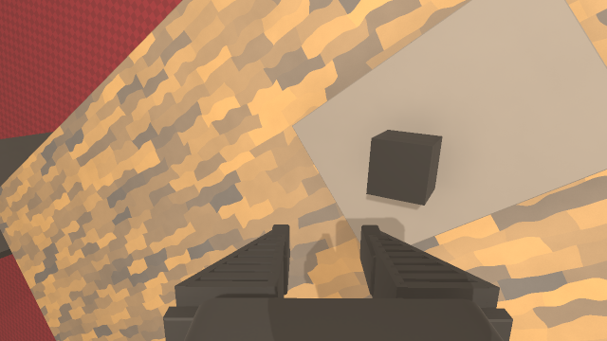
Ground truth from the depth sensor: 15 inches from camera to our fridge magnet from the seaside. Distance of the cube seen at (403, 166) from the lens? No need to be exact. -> 11 inches
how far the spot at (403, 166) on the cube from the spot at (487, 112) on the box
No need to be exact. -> 3 inches
